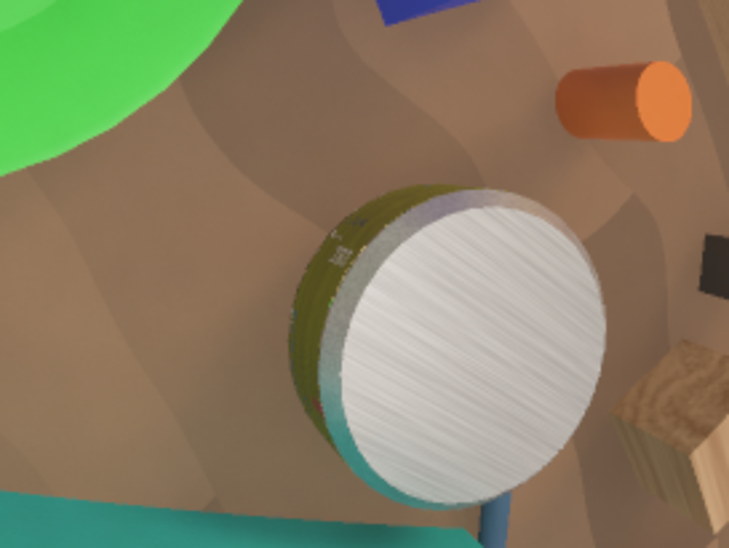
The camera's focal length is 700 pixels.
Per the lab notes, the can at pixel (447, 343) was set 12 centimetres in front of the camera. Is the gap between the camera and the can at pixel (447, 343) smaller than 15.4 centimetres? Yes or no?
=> Yes
